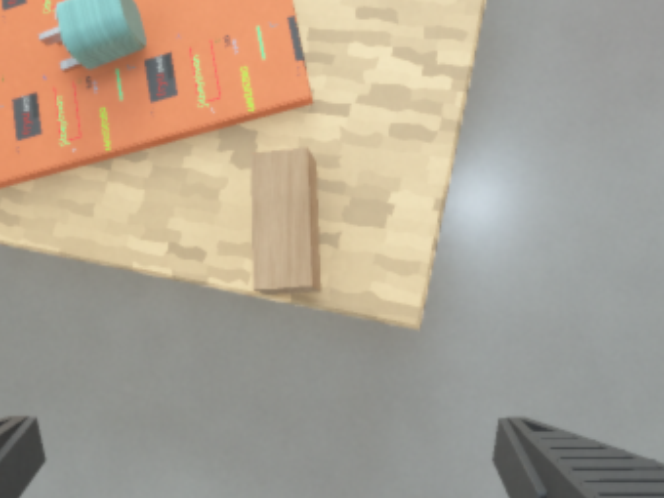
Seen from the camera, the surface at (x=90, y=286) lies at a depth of 112 centimeters.
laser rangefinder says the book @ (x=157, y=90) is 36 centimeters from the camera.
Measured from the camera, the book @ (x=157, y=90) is 36 centimeters away.
